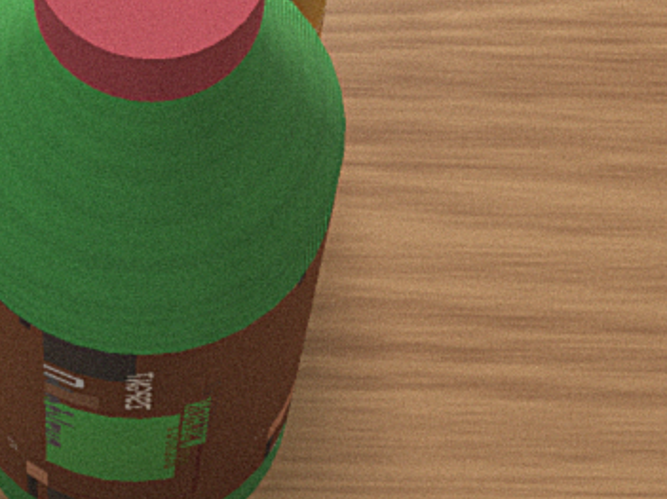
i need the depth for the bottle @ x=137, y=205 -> around 15.7 inches
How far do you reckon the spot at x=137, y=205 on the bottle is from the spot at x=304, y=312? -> around 2.7 inches
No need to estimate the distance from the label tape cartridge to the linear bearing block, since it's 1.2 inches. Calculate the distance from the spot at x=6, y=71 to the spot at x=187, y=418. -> around 3.2 inches
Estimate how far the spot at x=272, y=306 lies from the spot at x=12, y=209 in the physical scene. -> around 1.8 inches
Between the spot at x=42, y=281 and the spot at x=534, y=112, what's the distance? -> around 6.9 inches
